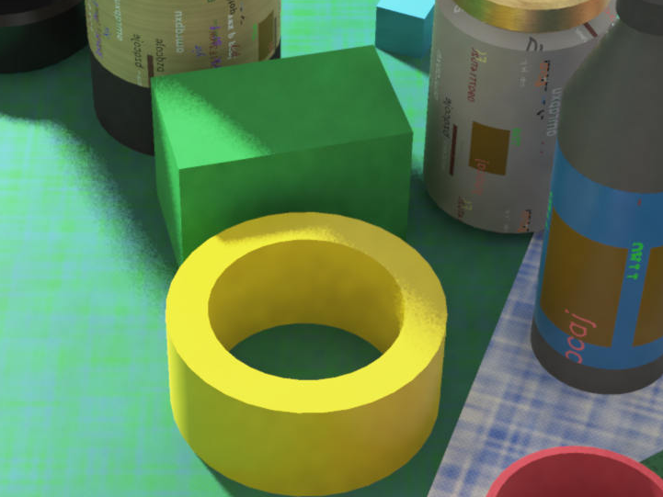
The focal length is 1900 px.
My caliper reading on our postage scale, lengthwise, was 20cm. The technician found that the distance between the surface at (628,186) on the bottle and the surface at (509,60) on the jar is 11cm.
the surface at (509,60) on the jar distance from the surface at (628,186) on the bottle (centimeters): 11
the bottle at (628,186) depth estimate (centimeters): 79
